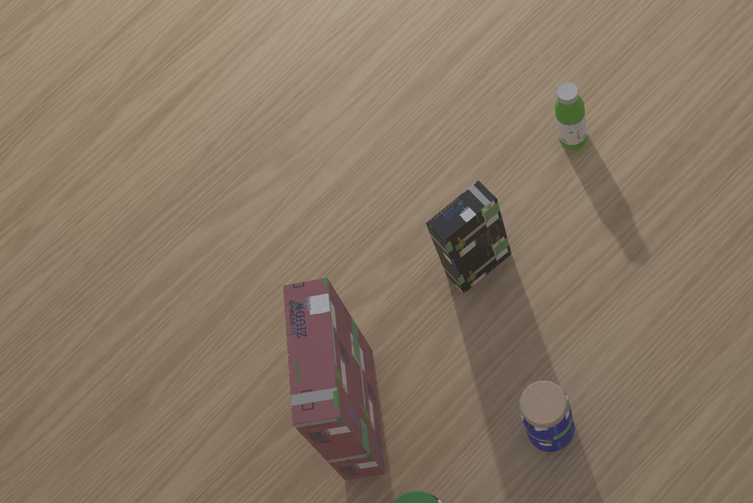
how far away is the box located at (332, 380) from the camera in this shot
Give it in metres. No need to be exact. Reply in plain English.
The z-distance from the camera to the box located at (332, 380) is 1.5 metres.
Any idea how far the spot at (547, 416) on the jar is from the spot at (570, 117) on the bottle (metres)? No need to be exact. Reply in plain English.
The distance from the spot at (547, 416) on the jar to the spot at (570, 117) on the bottle is 0.5 metres.
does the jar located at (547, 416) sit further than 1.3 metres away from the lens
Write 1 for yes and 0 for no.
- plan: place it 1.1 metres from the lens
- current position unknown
1
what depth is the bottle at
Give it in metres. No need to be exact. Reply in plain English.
In camera coordinates, the bottle has a depth of 1.8 metres.
